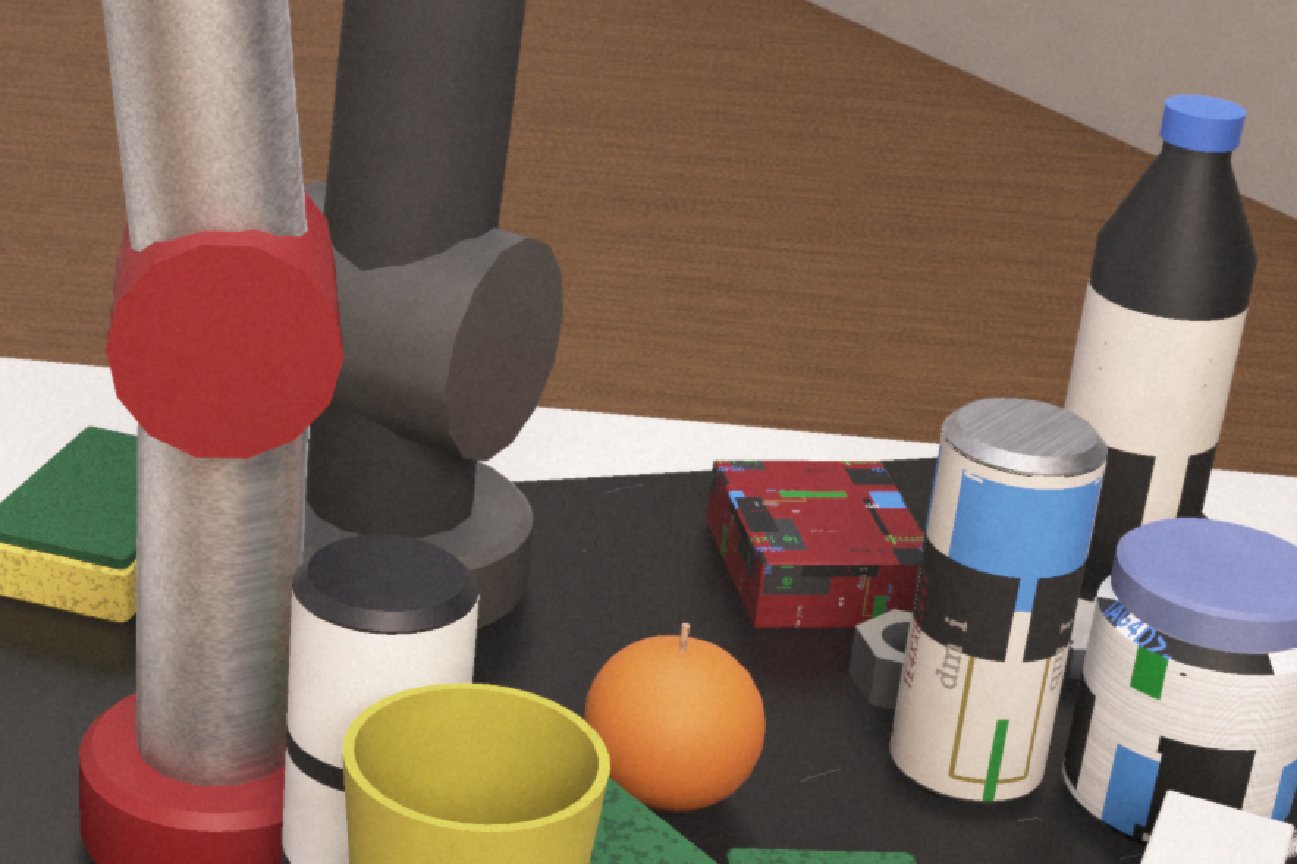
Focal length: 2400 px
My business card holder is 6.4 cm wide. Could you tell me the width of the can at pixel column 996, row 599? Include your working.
Distance ≈ 80.2 cm
Opposite edges: (916, 586), (1075, 617)
Apparent size = √((1075 − 916)² + (617 − 586)²) = 162 px
Real size = distance × apparent size / focal length = 80.2 × 162 / 2400 = 5.4 cm
